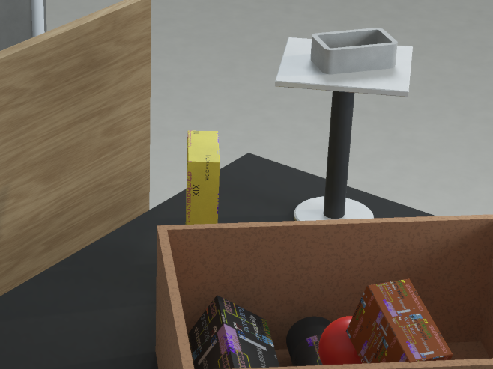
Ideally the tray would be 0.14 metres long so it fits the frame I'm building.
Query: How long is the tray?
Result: roughly 0.11 metres
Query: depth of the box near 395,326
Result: roughly 1.4 metres
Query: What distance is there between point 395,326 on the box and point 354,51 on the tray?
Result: roughly 0.54 metres
